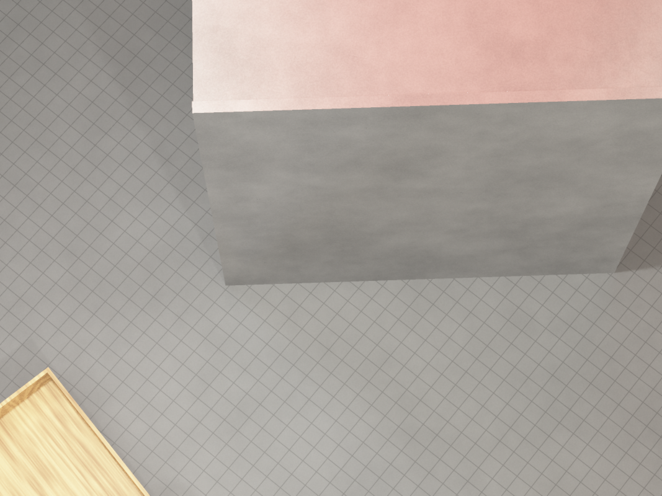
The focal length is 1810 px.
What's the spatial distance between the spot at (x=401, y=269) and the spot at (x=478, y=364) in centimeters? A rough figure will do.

8

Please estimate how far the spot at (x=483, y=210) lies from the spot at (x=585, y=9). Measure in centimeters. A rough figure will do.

17

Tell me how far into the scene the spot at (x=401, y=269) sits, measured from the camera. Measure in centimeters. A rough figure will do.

116

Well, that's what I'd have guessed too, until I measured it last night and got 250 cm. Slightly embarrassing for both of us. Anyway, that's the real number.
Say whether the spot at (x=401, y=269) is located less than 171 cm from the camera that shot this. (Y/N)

N

